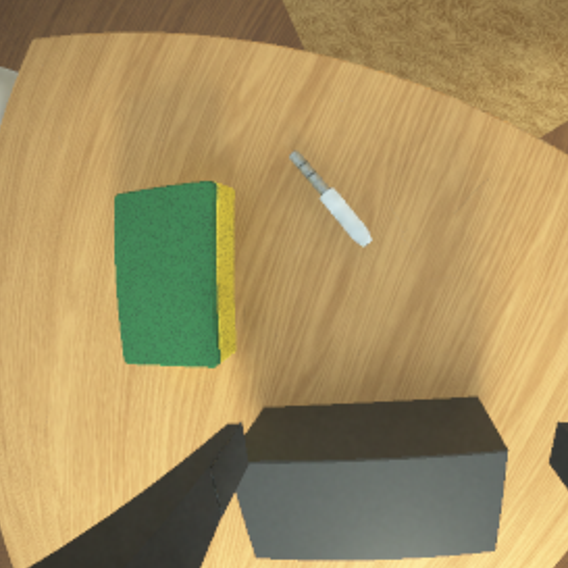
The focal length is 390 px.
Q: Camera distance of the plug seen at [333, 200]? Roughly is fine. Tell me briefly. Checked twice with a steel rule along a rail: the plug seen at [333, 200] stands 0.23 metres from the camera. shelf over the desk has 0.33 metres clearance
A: The camera sees the plug seen at [333, 200] at a depth of 0.23 metres.
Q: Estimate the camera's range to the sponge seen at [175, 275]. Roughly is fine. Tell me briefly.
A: The distance between the lens and the sponge seen at [175, 275] is 0.23 metres.
